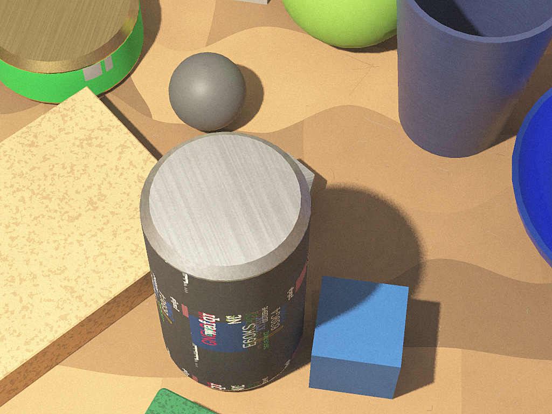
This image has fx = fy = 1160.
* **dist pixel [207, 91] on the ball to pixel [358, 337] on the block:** 15 cm
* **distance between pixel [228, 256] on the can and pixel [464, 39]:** 15 cm
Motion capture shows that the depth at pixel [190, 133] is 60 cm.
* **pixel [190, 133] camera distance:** 60 cm
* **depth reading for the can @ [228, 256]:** 43 cm
